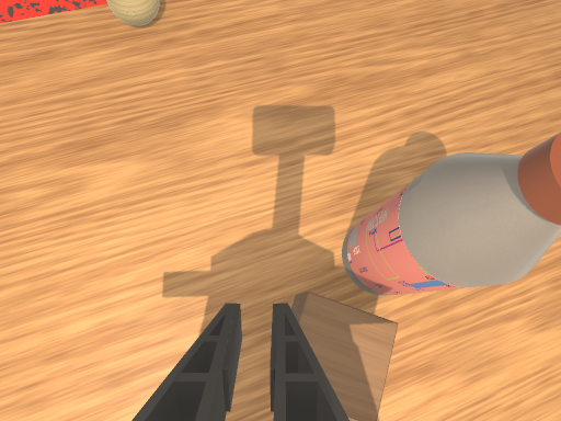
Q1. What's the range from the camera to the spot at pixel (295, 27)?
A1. It's 32.6 cm away.

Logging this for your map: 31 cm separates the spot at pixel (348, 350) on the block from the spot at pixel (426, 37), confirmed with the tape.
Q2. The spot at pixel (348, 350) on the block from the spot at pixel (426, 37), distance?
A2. I get 31 cm.

